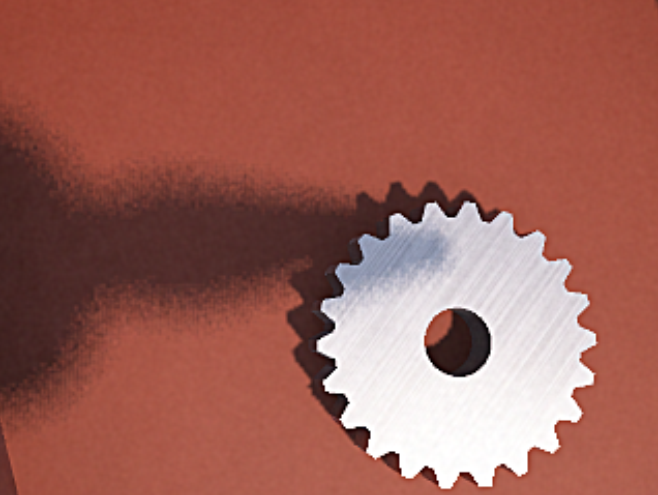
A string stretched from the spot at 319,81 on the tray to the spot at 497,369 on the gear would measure 2.8 inches.
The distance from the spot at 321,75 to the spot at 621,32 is 2.7 inches.
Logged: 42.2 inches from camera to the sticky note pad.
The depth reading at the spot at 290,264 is 9 inches.
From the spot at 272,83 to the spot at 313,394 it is 2.6 inches.
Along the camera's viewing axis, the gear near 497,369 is 8.7 inches out.
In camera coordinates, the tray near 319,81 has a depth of 9.2 inches.
